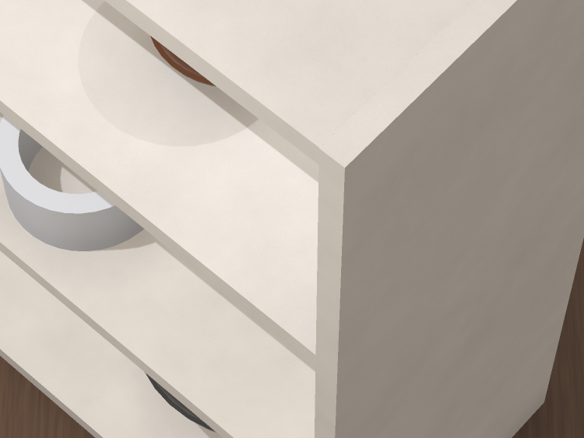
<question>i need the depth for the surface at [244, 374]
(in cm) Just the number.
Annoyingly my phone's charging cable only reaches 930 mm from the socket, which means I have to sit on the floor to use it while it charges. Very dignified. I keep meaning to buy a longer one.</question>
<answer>129</answer>
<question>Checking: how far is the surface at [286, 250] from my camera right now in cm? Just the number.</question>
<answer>110.3</answer>
